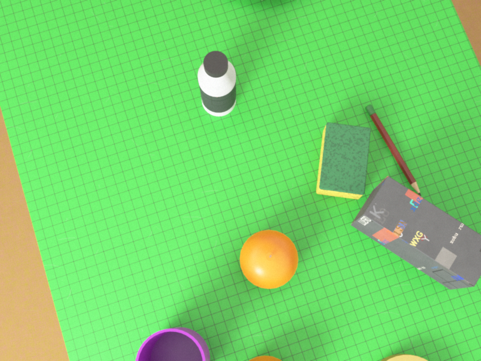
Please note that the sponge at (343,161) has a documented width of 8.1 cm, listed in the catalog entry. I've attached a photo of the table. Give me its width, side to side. 8.1 cm
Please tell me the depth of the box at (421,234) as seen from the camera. 98.9 cm
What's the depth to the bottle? 101.5 cm
